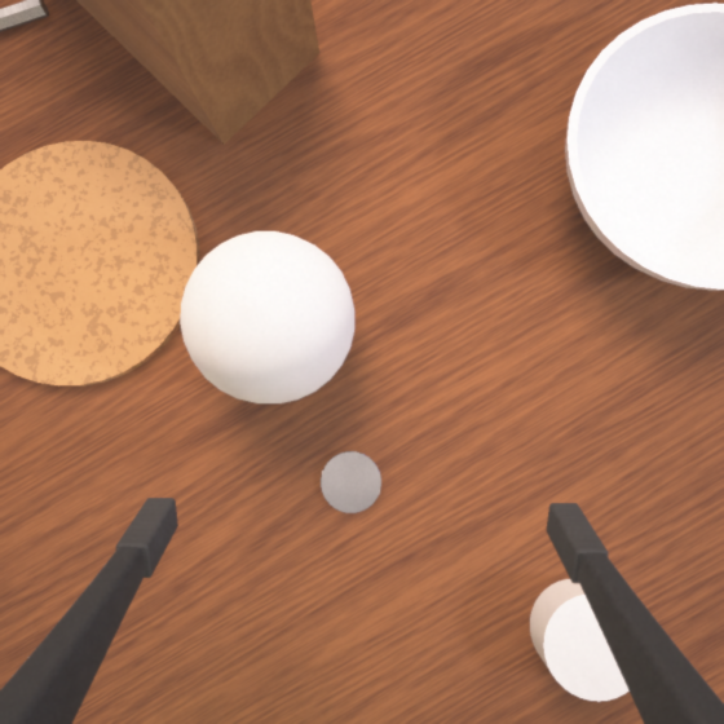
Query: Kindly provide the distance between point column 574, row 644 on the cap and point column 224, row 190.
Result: 20.6 cm.
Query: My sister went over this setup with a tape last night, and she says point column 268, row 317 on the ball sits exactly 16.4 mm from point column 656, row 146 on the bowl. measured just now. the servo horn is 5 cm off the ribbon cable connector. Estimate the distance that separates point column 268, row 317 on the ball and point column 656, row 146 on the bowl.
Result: 16.4 mm can't be right. It looks like about 16.4 cm.
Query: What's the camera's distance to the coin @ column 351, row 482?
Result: 20.8 cm.
